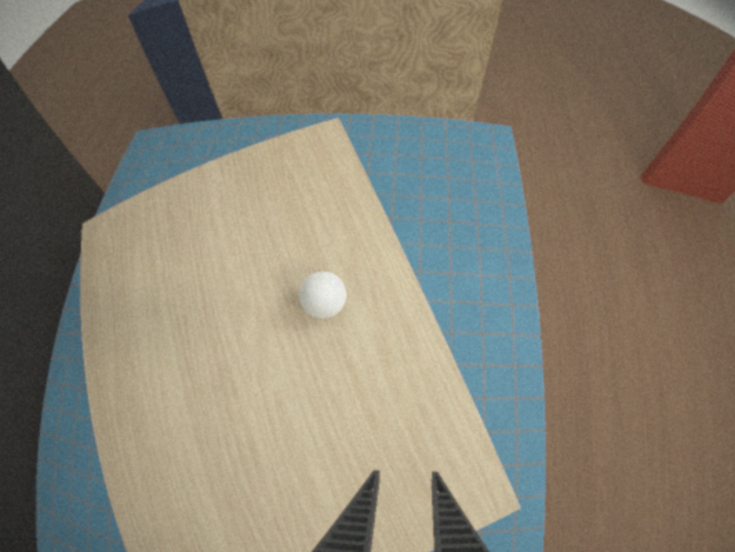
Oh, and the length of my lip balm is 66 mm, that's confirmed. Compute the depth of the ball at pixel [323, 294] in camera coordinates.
305 mm
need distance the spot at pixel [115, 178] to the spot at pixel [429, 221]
418 mm
